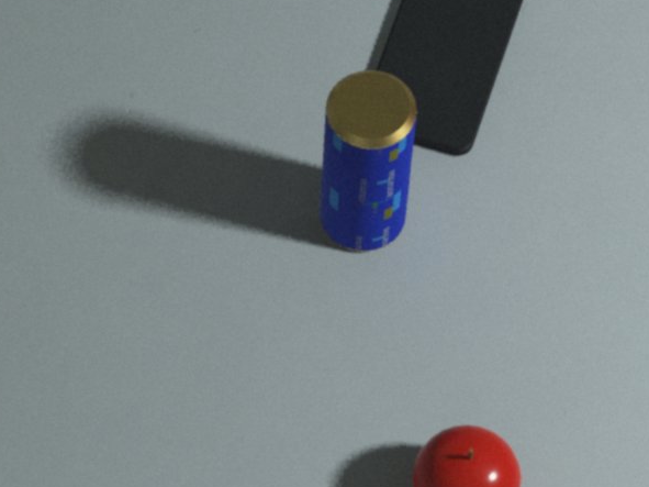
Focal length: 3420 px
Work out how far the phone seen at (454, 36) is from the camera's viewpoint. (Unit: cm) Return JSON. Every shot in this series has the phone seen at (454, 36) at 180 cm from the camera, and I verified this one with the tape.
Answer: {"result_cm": 180}
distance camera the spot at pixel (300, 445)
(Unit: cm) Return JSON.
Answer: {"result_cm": 169}
